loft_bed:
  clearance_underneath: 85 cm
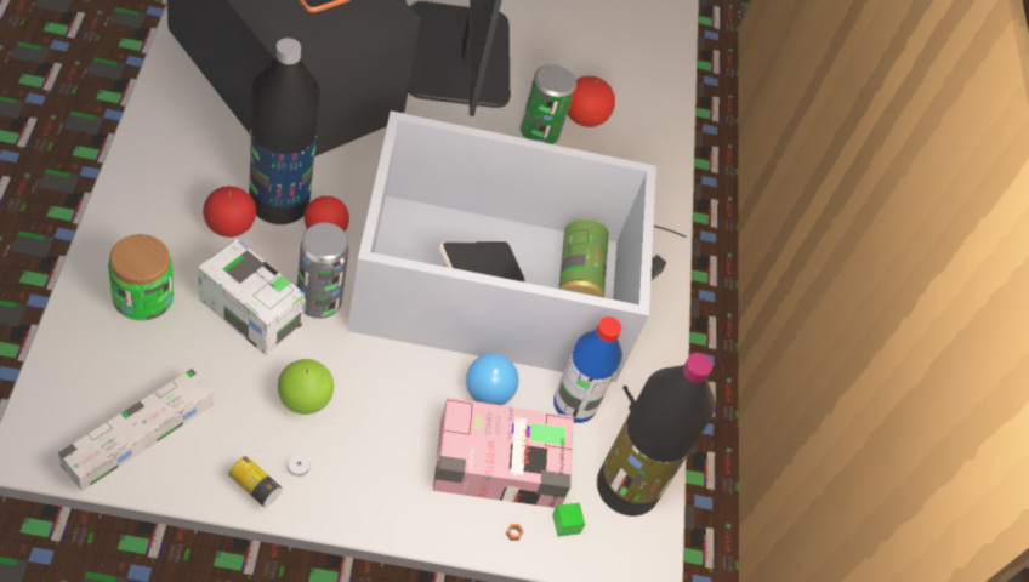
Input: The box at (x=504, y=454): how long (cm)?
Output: 17 cm.
